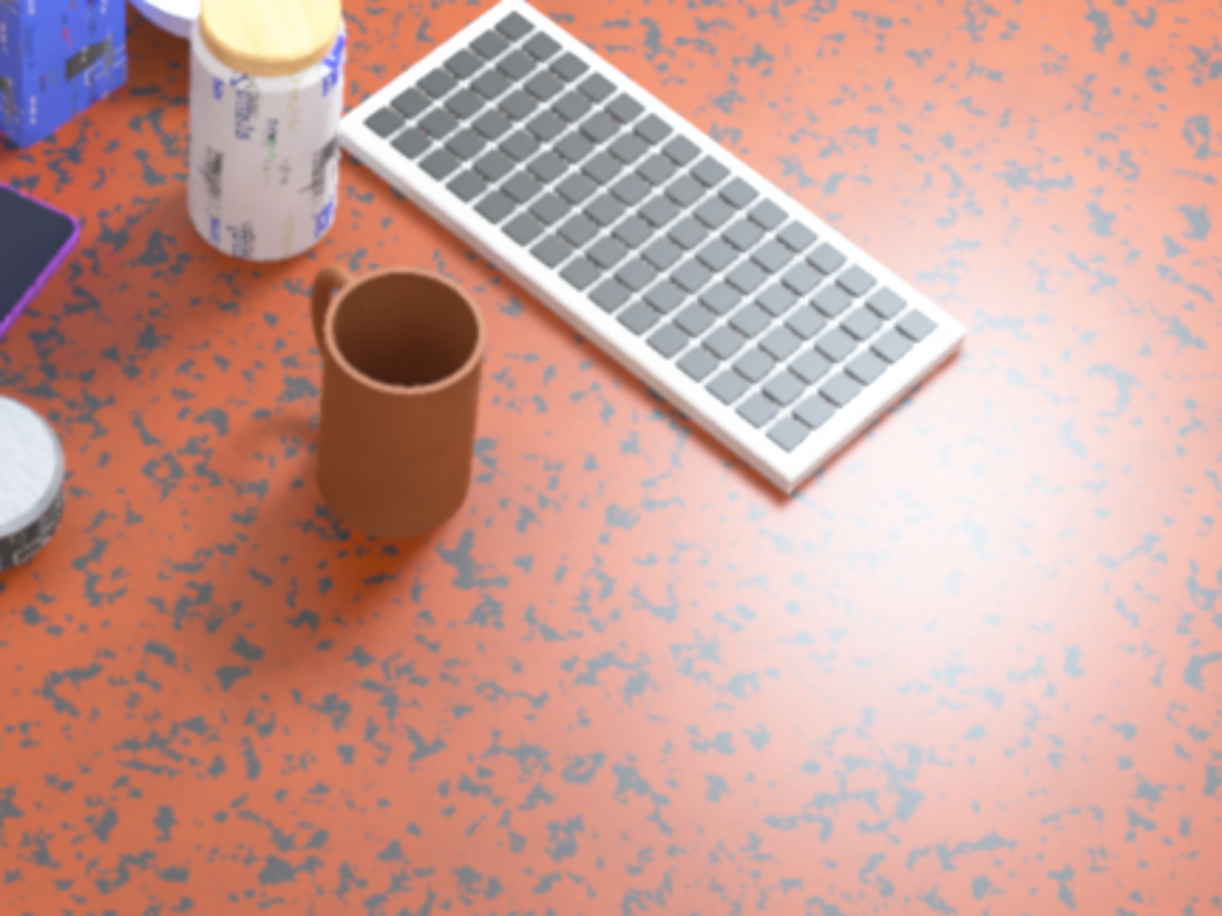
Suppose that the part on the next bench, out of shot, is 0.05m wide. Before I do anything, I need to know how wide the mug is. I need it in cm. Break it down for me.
Depth: about 183.4 cm
Edge pixels: (321, 401), (477, 401)
Apparent span = 477 - 321 = 156 px
Focal length: about 4090 px
Actual span = depth * apparent span / focal length = 183.4 * 156 / 4090 = 7.0 cm
